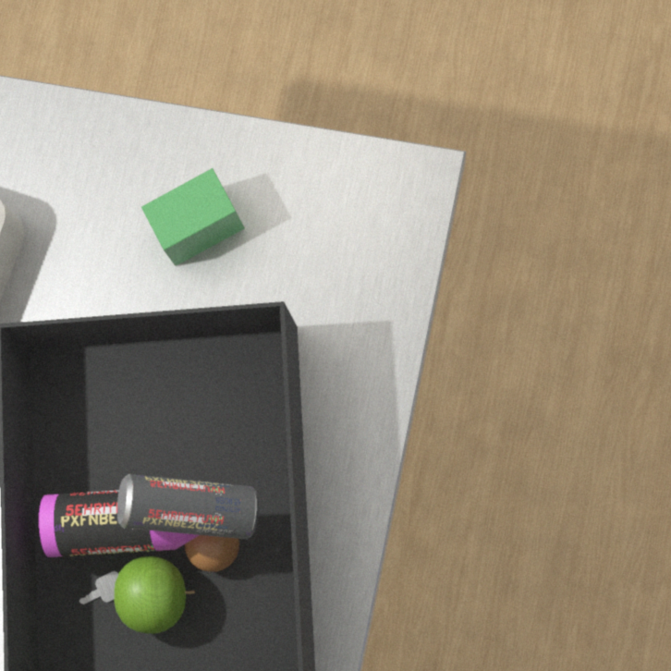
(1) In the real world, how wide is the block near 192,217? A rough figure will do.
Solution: 0.1m.
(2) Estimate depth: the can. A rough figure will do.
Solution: 1.7m.
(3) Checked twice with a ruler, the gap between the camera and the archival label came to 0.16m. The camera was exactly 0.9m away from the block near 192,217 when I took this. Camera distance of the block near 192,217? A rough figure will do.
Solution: 0.9m.
